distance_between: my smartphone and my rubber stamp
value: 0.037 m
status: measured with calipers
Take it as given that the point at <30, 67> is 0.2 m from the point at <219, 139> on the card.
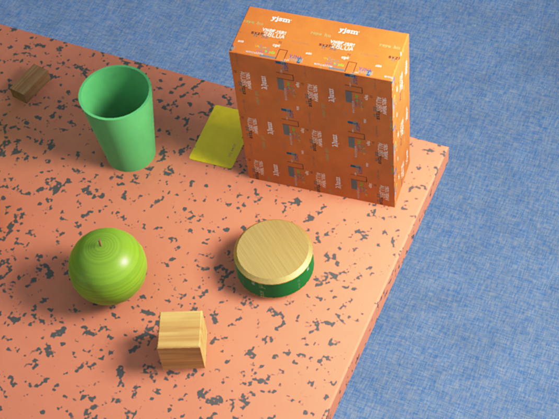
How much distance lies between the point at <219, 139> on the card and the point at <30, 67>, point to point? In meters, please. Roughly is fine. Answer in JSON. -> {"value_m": 0.2}
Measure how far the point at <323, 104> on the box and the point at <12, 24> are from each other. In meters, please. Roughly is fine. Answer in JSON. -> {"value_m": 1.4}
